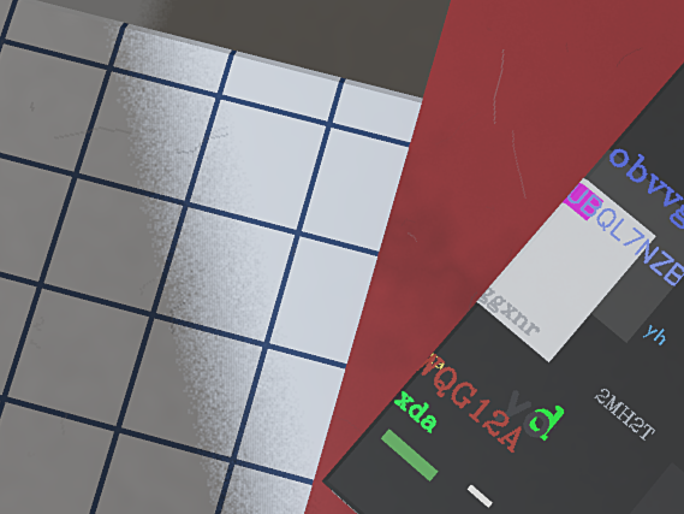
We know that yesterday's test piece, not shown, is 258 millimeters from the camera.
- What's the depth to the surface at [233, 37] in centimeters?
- 130.8 cm.
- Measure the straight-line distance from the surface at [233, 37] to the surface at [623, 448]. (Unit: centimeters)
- 107.6 cm.
